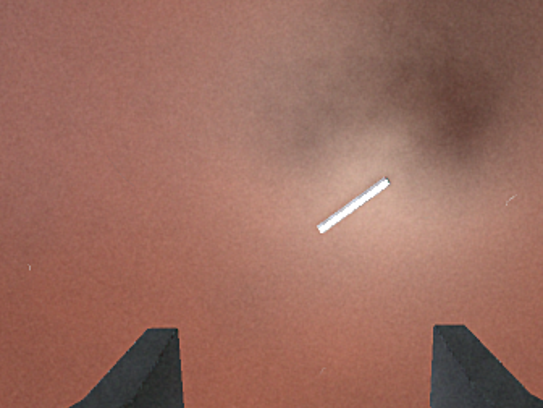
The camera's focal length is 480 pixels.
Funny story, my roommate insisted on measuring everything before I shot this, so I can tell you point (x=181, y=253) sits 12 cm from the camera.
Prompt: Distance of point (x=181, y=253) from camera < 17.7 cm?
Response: Yep

